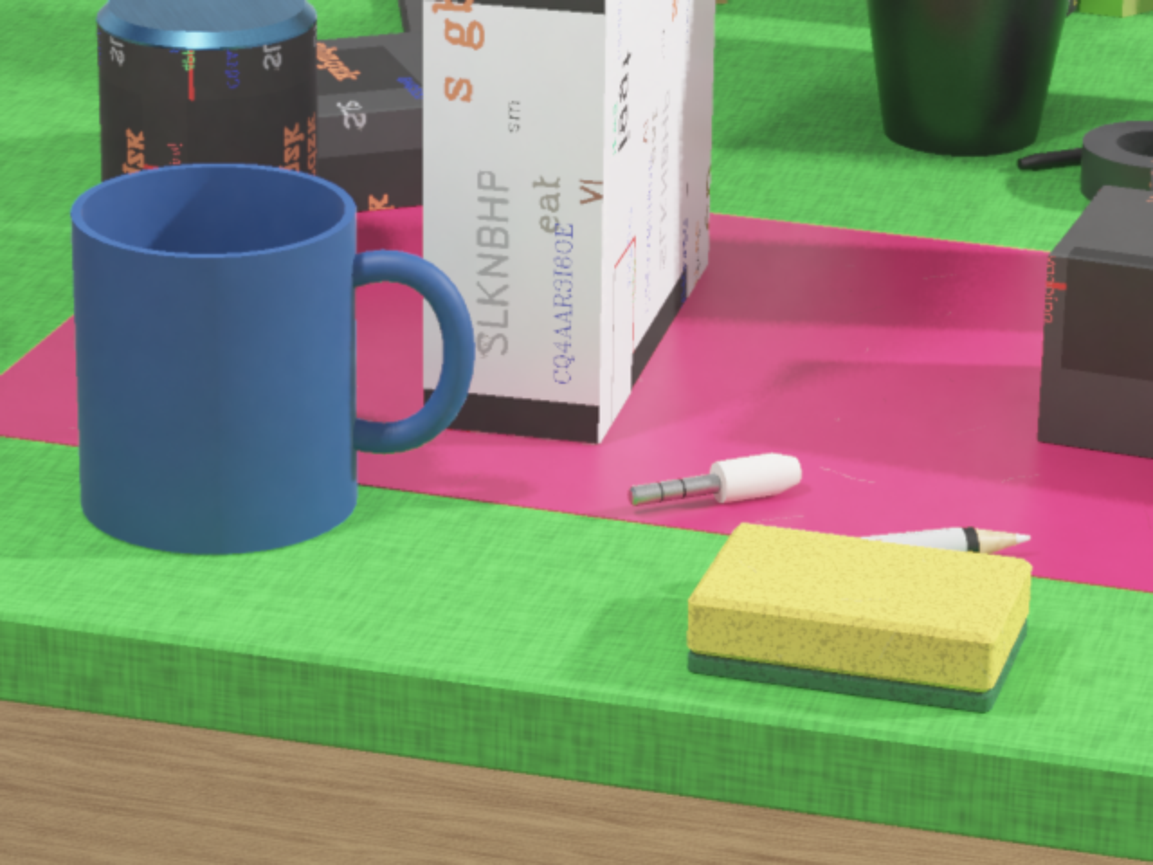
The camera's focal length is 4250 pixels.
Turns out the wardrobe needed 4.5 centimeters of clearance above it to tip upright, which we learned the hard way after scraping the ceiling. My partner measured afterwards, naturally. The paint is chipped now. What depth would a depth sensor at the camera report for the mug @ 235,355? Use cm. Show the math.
True span ≈ 12.1 cm
Edges: (75, 363), (475, 350)
Span in pixels = √((475 − 75)² + (363 − 350)²) = 400 px
Depth = focal length × true span ÷ span in pixels = 4250 × 12.1 ÷ 400 = 128.6 cm
